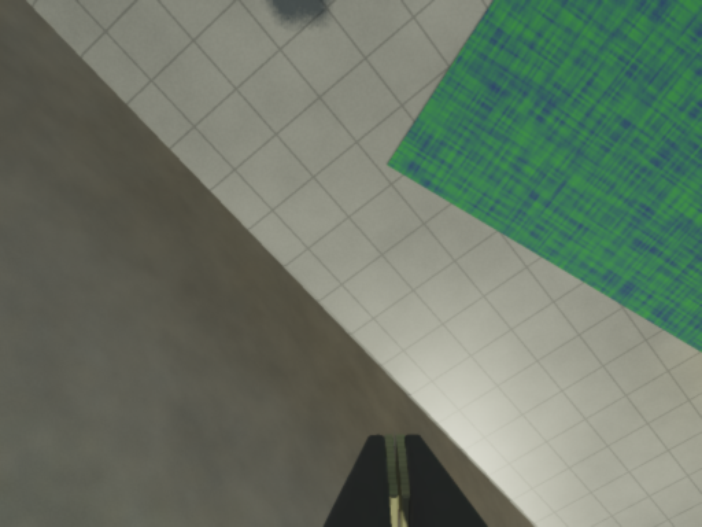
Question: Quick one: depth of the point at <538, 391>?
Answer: 27.4cm

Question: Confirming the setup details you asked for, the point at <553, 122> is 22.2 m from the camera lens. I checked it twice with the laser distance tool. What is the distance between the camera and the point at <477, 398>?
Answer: 27.6cm

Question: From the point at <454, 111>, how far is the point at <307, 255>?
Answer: 7.9cm

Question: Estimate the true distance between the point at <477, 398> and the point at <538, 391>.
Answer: 2.7cm

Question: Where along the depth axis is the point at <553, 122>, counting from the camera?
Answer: 22.2 m can't be right. It looks like about 22.2cm.

